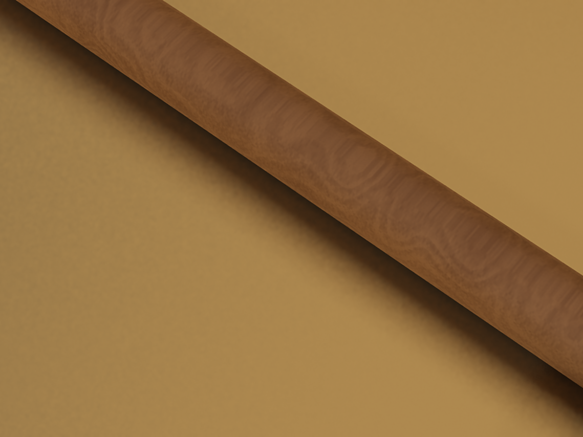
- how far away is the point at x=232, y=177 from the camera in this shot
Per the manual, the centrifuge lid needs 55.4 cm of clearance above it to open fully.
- 45.2 cm or so.
